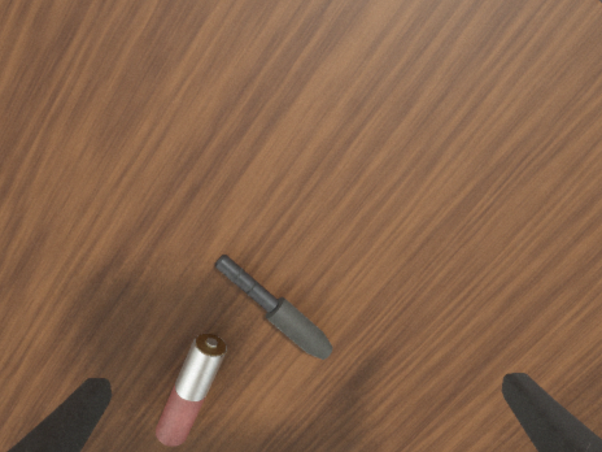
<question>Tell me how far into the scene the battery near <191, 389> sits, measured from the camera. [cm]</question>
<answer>16.2 cm.</answer>
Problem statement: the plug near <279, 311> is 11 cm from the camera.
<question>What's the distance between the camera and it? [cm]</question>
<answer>11 cm.</answer>
